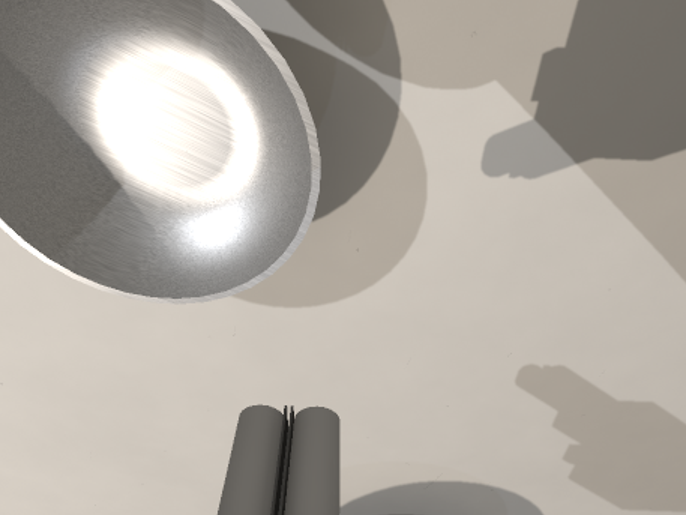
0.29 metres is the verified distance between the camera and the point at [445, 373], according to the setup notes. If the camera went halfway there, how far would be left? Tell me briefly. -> That would be 0.145 metres.
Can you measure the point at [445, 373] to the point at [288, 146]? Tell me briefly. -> Straight line: 0.184 metres.
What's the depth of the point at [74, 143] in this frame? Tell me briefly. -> That's 0.193 metres.
